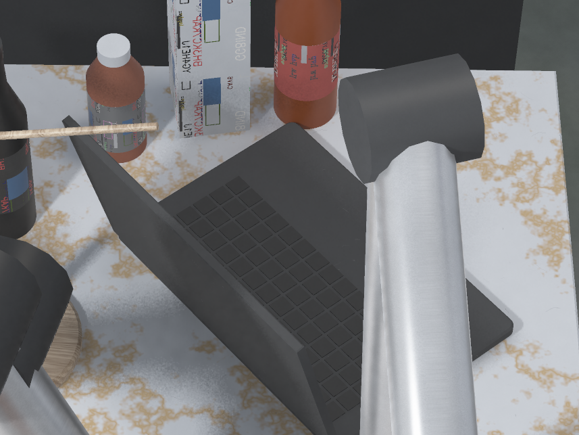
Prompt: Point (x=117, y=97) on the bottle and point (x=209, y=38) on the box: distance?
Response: approximately 0.3 ft

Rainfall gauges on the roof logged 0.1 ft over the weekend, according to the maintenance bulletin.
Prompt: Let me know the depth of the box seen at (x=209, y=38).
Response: approximately 7.4 ft

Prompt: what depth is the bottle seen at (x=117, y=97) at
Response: approximately 7.4 ft

